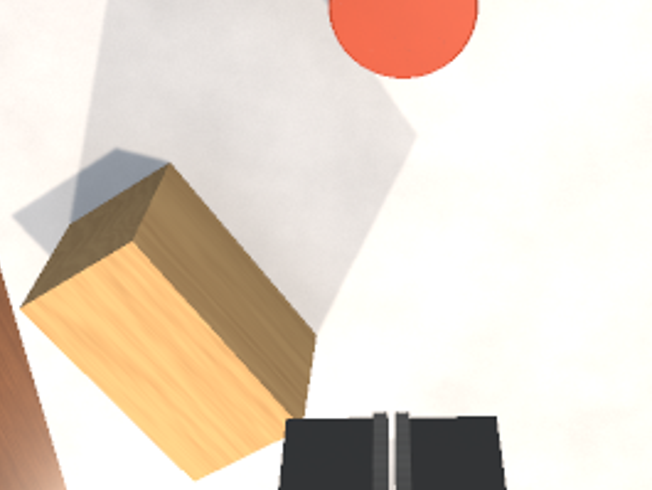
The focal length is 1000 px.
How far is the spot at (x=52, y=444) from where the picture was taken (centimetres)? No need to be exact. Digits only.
47
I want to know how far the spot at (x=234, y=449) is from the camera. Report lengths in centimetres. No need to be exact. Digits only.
38
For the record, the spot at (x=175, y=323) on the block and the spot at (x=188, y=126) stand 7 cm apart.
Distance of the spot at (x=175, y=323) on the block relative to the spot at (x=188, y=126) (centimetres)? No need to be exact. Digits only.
7
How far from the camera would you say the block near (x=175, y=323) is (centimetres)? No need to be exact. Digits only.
33
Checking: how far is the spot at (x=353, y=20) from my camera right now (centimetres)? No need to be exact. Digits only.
30
